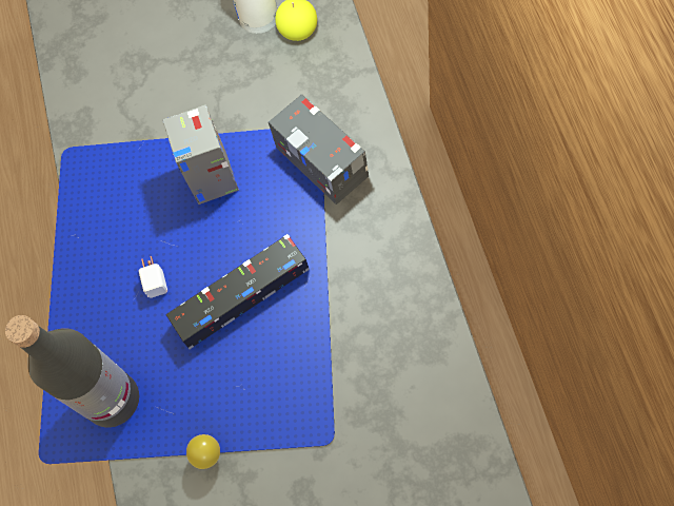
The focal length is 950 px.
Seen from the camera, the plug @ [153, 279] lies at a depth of 129 centimetres.
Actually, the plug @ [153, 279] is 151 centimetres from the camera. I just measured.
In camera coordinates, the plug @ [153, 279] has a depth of 151 centimetres.
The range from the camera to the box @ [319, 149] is 151 centimetres.
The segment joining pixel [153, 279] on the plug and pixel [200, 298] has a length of 9 centimetres.
